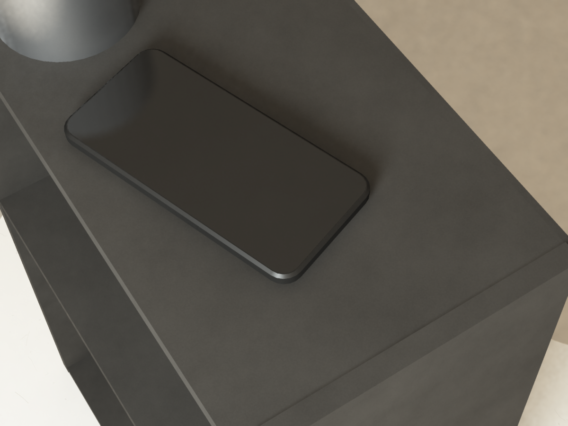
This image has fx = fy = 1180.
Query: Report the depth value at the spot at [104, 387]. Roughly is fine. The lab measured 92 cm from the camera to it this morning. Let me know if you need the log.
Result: 92 cm
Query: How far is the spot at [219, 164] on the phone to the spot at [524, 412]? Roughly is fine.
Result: around 55 cm
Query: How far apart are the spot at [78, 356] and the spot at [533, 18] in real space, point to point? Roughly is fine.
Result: around 136 cm
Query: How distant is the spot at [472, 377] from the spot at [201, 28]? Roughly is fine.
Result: around 18 cm
